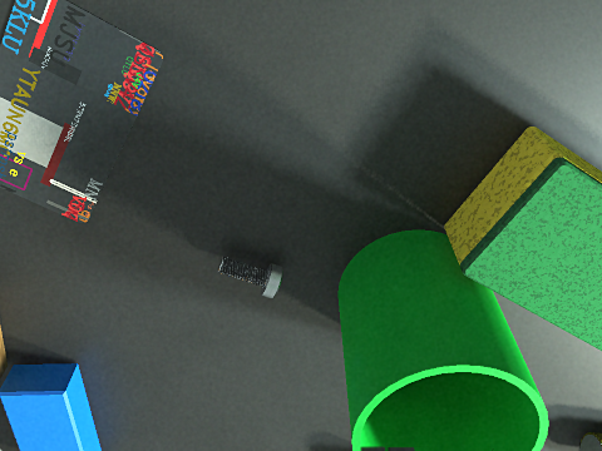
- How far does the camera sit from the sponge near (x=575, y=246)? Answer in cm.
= 23.4
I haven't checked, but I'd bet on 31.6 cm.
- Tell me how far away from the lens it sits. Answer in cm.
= 23.4
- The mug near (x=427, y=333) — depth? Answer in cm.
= 21.4
